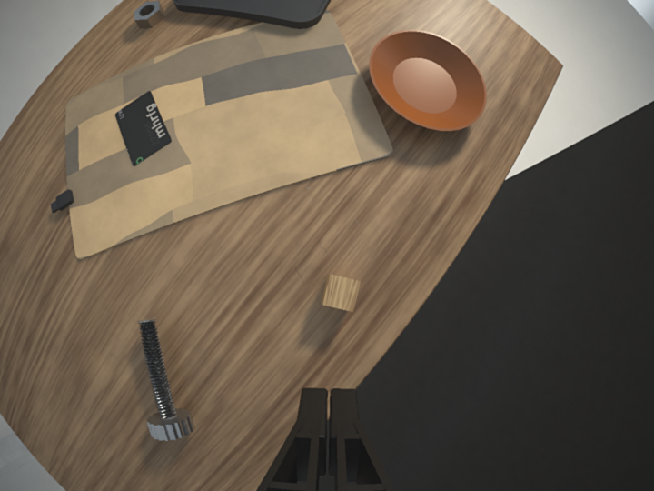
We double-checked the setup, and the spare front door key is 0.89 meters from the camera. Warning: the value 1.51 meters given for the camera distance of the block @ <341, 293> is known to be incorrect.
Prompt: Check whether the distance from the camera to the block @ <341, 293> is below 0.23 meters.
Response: nope

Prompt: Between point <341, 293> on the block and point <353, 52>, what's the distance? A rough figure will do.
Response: roughly 0.29 meters

